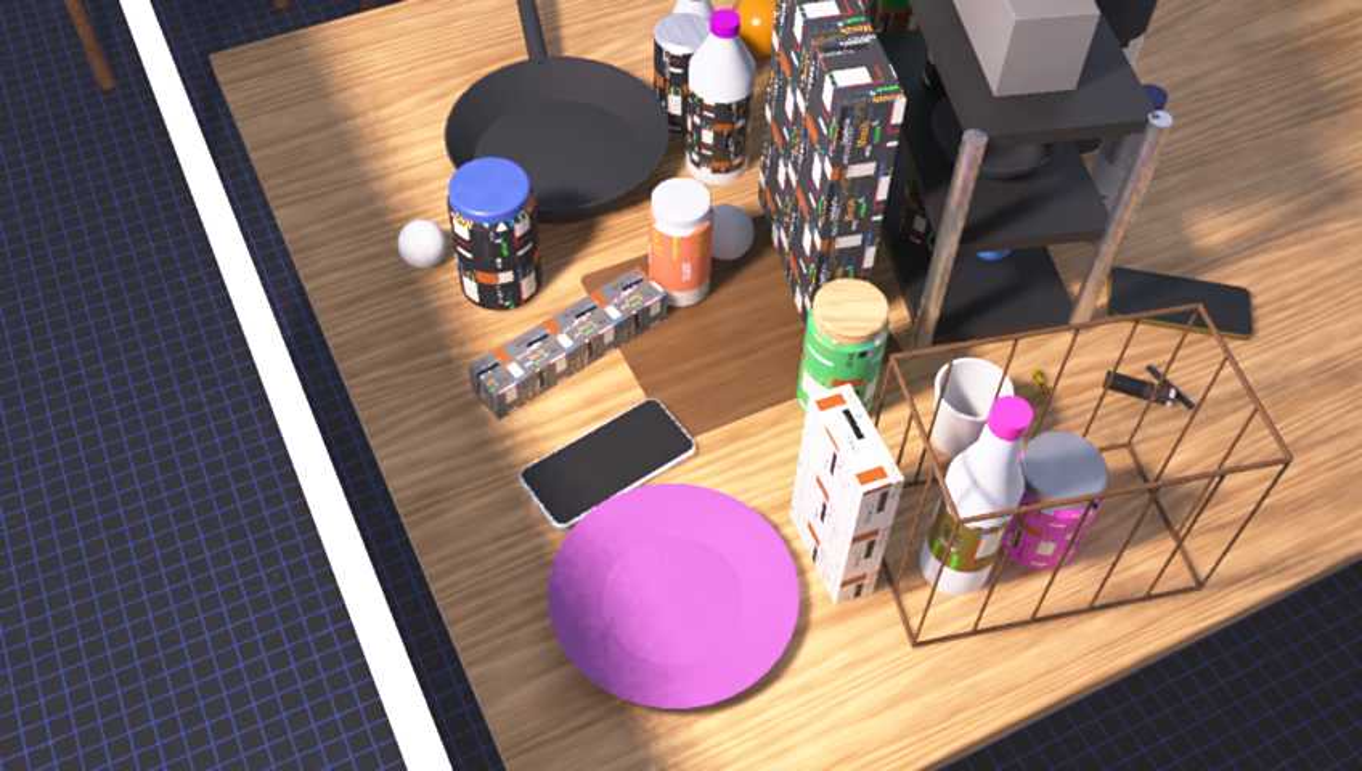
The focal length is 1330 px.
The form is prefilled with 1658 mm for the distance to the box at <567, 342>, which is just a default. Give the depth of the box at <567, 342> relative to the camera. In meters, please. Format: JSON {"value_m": 1.255}
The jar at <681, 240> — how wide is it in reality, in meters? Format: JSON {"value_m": 0.058}
